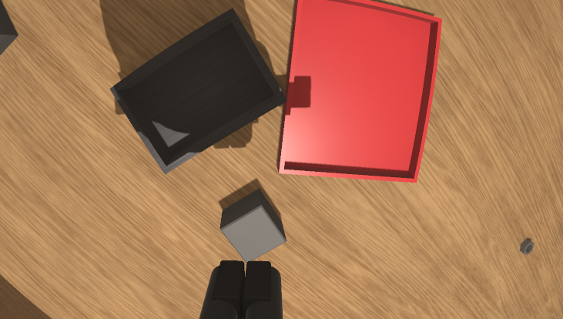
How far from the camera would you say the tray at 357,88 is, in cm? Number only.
24.8

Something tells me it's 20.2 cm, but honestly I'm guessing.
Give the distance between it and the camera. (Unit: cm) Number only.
24.8

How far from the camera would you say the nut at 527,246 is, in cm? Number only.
31.2

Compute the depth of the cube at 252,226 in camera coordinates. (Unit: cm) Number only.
23.4

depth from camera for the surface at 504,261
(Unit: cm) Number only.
32.3

